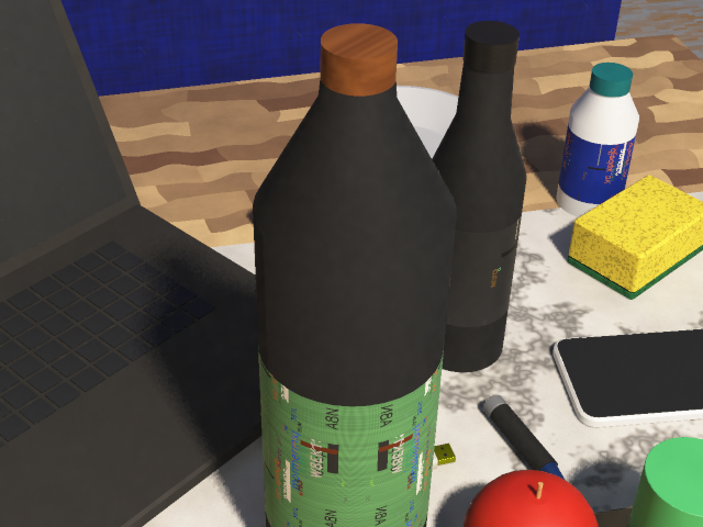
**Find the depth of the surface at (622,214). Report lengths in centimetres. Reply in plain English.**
Somewhere near 81.2 centimetres.

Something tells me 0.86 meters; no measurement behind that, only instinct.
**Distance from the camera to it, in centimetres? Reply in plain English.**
About 81.2 centimetres from the camera.

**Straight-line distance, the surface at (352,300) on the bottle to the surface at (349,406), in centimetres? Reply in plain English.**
Looks like 6.1 centimetres.

